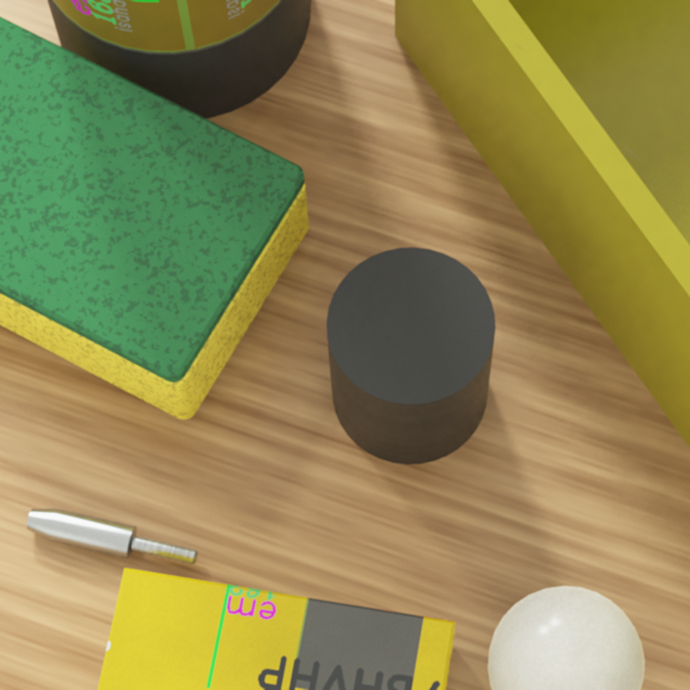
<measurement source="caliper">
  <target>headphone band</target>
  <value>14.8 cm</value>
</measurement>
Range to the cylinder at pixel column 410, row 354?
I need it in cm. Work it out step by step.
True size ≈ 4.1 cm
Edges: (329, 355), (491, 355)
Size in pixels = 491 - 329 = 162 px
Focal length ≈ 2130 px
Depth = focal length * true size / size in pixels = 2130 * 4.1 / 162 = 53.9 cm
